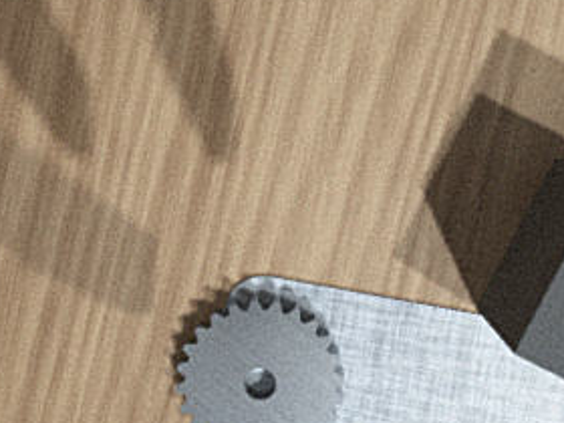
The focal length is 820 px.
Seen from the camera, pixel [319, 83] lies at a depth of 23 cm.
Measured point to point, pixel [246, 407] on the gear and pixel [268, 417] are 0.7 cm apart.
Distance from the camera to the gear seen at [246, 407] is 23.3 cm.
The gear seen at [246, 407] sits 23.3 cm from the camera.
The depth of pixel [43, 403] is 24.4 cm.
